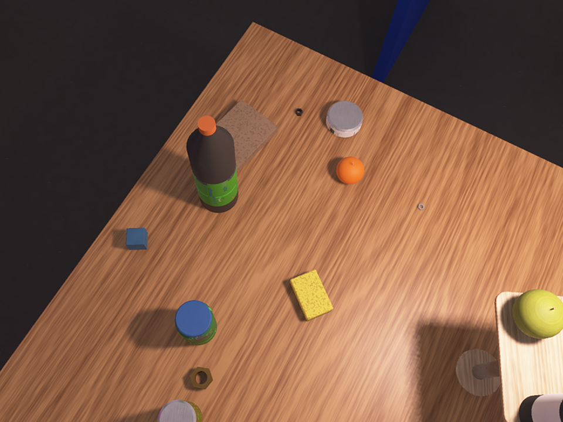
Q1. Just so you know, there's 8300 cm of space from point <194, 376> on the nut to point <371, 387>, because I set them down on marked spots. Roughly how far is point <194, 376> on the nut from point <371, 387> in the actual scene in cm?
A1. That 8300 cm doesn't fit this picture. I'd estimate 35 cm.

